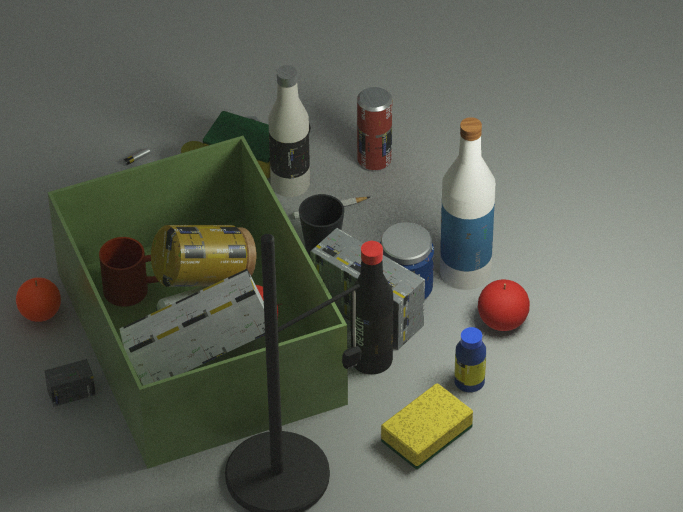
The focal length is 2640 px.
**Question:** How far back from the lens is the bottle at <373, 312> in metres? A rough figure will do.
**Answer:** 3.7 metres.

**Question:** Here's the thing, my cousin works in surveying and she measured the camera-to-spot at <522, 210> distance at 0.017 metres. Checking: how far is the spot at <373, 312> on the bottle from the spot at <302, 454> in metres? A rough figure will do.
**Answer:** 0.2 metres.

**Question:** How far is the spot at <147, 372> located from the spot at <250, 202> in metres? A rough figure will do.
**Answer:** 0.4 metres.

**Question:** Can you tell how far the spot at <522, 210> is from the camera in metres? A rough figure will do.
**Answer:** It looks closer to 4 metres, so I'd double-check that 0.017 metres.

